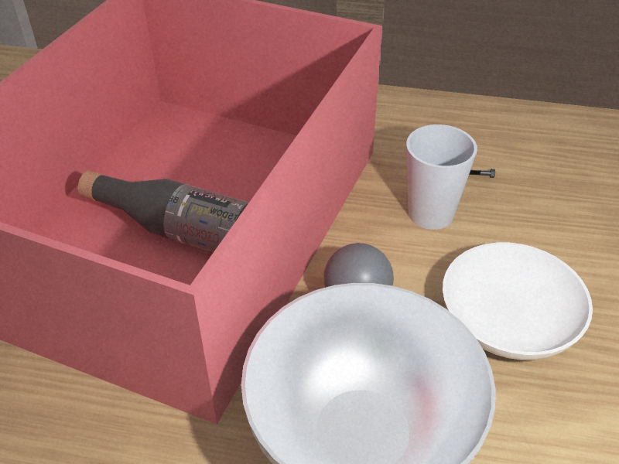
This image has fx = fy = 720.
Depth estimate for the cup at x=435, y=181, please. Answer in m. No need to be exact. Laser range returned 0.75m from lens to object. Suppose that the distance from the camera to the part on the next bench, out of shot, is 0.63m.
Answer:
0.75m.
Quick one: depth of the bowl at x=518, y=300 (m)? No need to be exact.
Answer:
0.73m.
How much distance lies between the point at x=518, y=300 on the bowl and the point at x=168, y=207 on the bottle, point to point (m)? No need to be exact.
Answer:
0.37m.
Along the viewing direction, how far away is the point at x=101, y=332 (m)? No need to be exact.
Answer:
0.61m.
